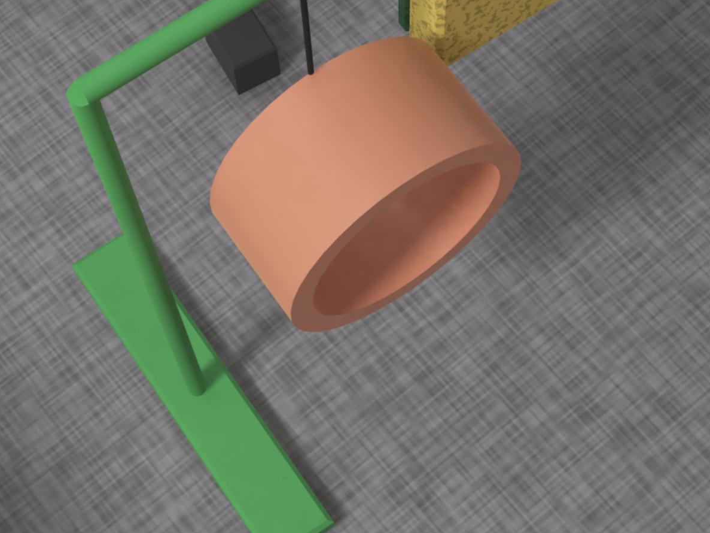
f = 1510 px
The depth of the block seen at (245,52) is 681 millimeters.
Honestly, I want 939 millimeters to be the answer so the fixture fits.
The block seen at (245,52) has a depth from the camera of 681 millimeters.
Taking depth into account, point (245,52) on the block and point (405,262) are 187 millimeters apart.
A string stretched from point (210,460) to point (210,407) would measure 23 millimeters.
